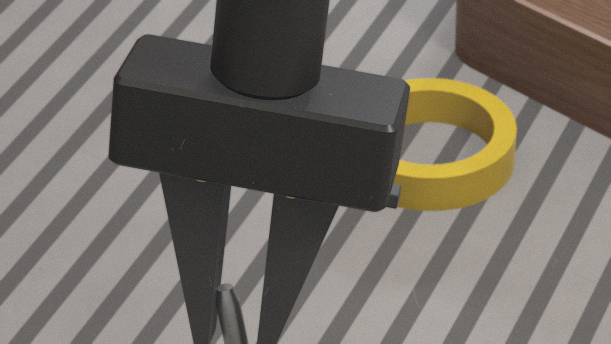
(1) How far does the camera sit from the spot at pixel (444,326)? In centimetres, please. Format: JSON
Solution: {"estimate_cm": 108}
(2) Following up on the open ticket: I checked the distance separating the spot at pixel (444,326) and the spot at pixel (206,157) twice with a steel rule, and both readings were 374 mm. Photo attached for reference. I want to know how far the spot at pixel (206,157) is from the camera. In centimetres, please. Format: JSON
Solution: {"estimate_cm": 73.5}
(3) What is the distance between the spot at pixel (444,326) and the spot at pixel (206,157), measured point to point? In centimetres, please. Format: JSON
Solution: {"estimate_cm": 37.4}
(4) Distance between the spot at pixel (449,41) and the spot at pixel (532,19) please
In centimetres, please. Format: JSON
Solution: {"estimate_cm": 9.8}
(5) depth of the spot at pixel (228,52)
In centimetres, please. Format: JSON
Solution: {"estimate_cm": 71.9}
